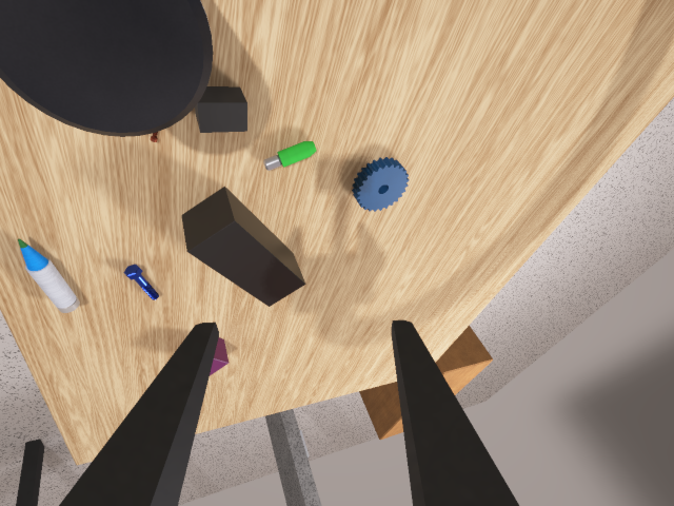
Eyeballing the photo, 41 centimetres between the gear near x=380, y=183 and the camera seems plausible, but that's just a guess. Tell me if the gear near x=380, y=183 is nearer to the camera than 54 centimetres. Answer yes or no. Yes
